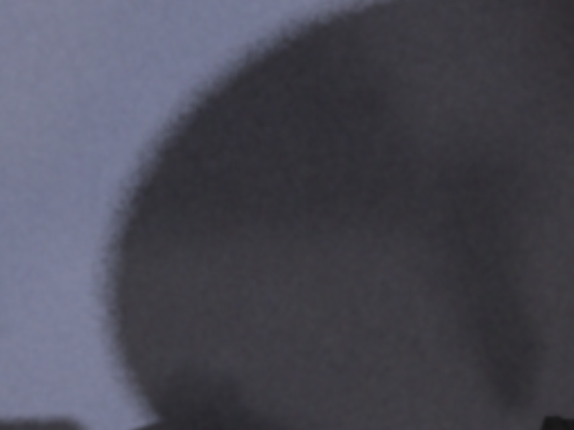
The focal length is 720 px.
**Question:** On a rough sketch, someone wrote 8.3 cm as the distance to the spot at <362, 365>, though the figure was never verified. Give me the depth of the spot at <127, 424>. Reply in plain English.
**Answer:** The spot at <127, 424> is at a depth of 9.5 cm.

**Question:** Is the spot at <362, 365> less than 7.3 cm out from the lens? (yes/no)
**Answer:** no

